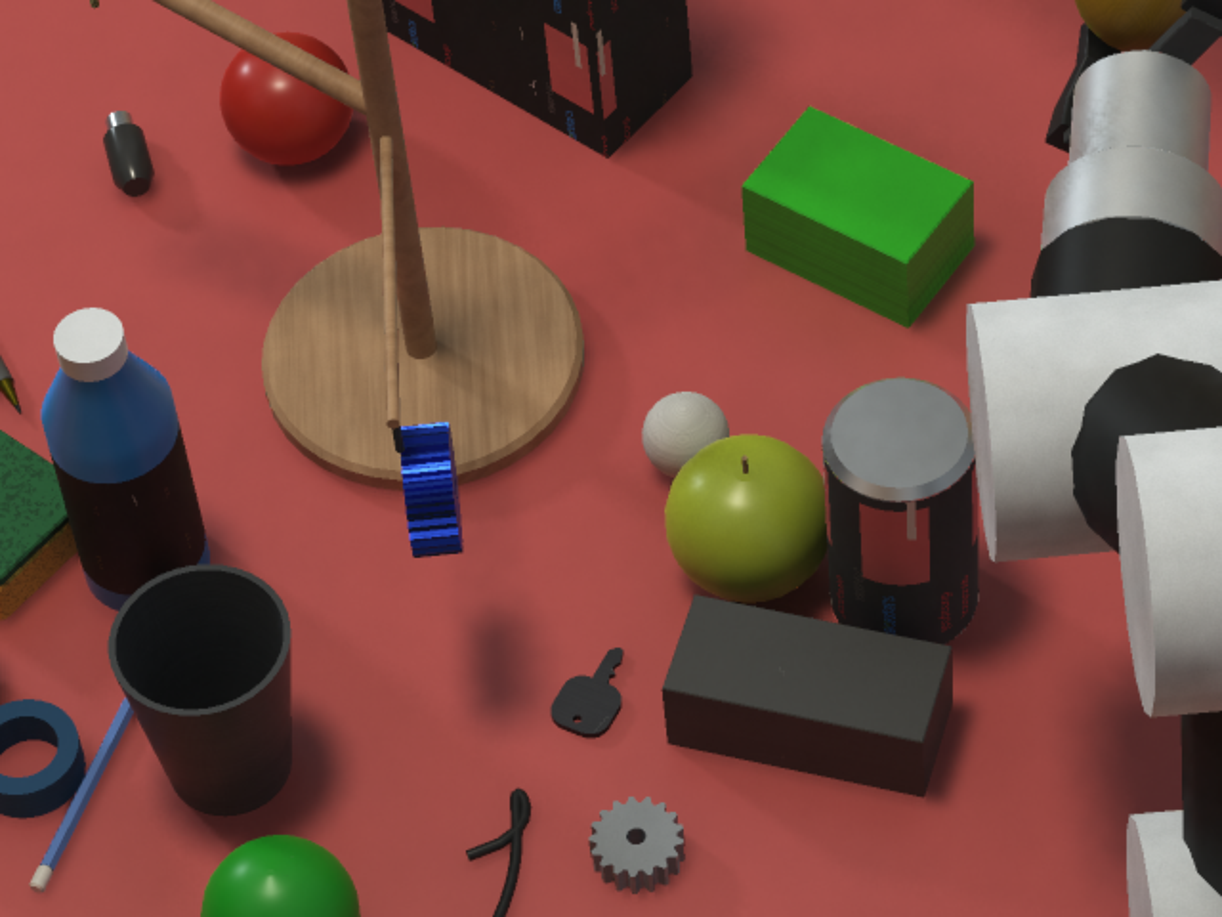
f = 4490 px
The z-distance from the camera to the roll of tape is 1.95 m.
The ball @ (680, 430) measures 0.04 m across.
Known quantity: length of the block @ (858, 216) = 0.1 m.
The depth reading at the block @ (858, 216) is 1.99 m.
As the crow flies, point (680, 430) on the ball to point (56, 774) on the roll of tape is 0.31 m.
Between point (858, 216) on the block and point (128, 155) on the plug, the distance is 0.35 m.
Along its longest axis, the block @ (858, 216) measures 0.1 m.
